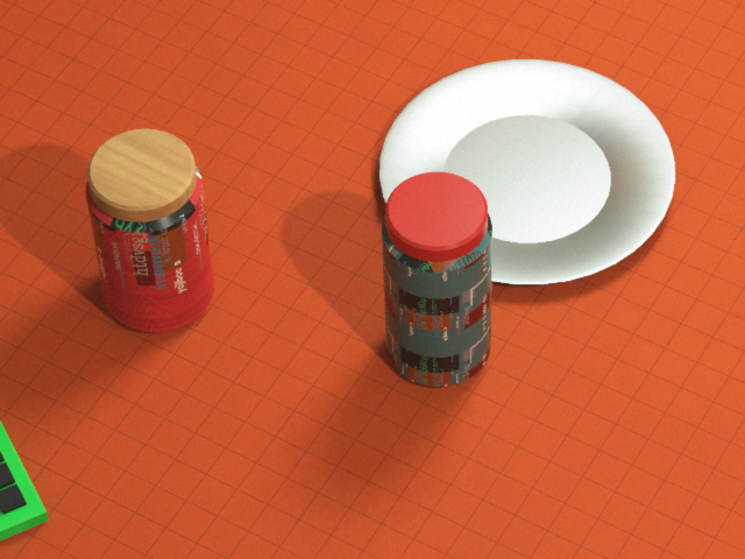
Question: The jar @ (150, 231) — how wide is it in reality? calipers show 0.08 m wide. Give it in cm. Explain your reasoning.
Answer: Physical size = 8.0 cm (as stated)
So the width is 8.0 cm.
